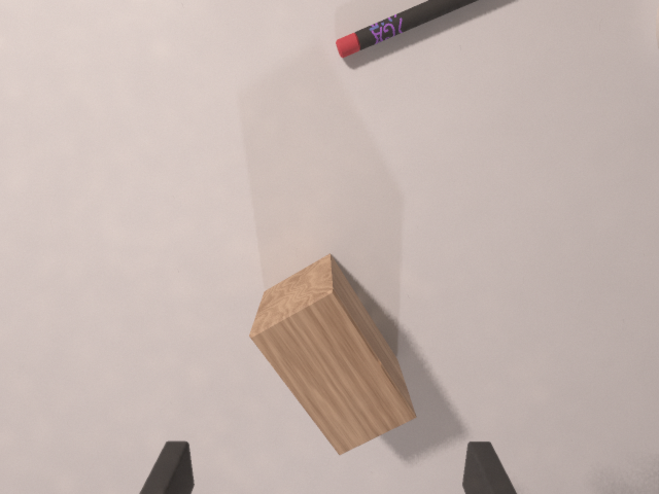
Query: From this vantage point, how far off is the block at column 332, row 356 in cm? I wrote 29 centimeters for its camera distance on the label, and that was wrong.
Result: 22.6 centimeters.
